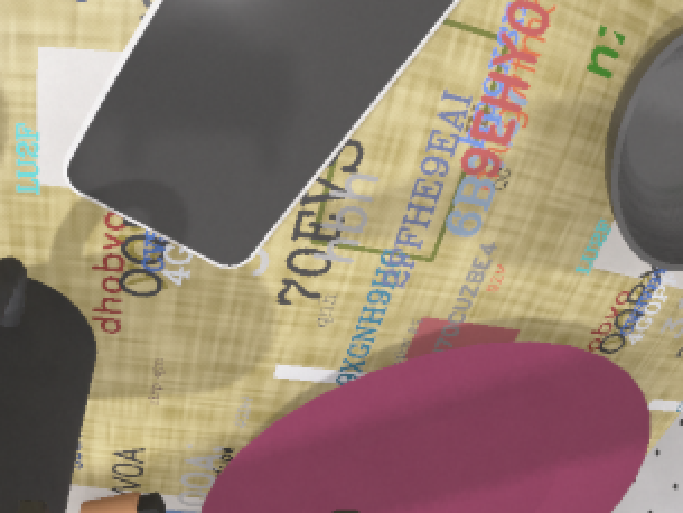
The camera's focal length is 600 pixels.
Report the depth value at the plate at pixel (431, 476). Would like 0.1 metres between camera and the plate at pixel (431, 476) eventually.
0.298 metres
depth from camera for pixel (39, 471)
0.146 metres
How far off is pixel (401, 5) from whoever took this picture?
0.166 metres
